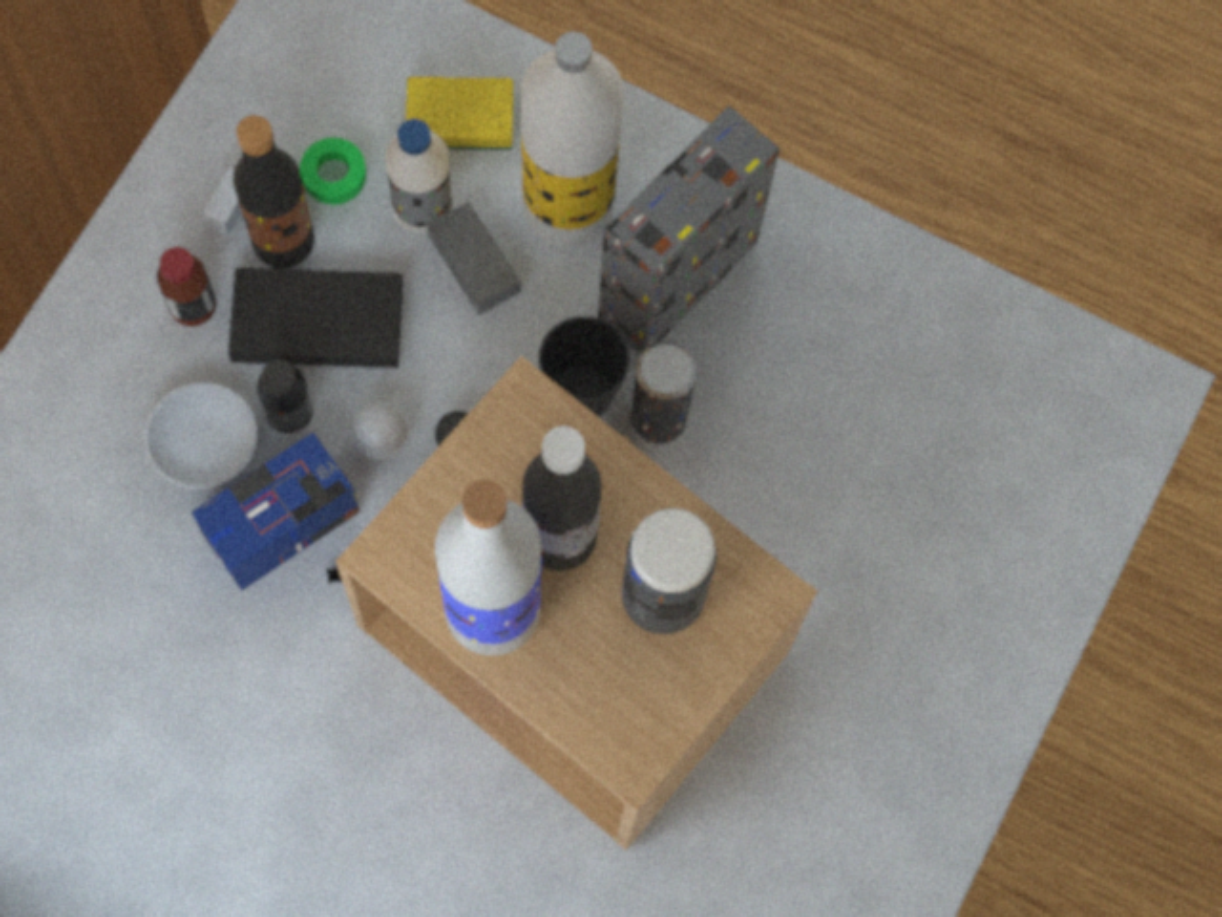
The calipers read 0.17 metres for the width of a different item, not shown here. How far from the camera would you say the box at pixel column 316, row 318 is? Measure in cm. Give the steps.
True span ≈ 9.1 cm
Edge pixels: (313, 363), (317, 270)
Span in the image = √((317 − 313)² + (363 − 270)²) = 93 px
Focal length ≈ 2240 px
Depth = focal length × true span ÷ span in the image = 2240 × 9.1 ÷ 93 = 219.2 cm
